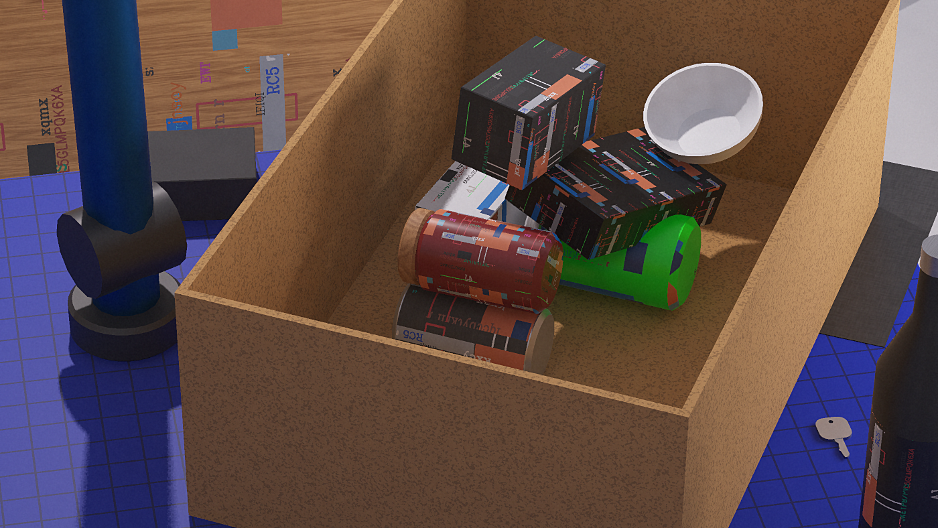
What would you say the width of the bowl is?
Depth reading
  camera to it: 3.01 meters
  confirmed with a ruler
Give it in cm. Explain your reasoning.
Distance ≈ 301.0 cm, as given
Edges: (643, 113), (762, 113)
Apparent size = 762 - 643 = 119 px
Focal length ≈ 3090 px
Physical size = distance · apparent size / focal length = 301.0 · 119 / 3090 = 11.6 cm
